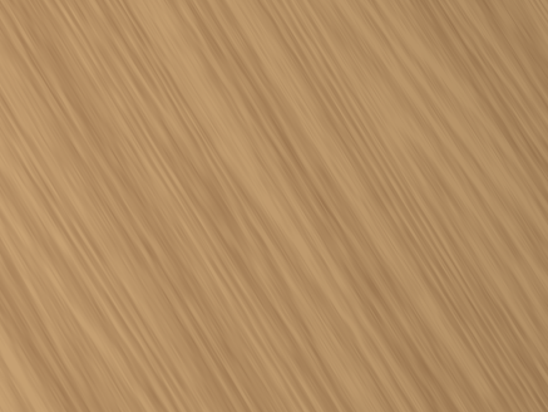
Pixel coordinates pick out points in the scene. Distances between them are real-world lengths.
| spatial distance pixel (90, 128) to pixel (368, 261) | 9.9 cm |
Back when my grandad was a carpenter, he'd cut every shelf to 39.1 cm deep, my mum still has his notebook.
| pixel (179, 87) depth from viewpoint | 23.1 cm |
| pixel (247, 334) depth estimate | 21.8 cm |
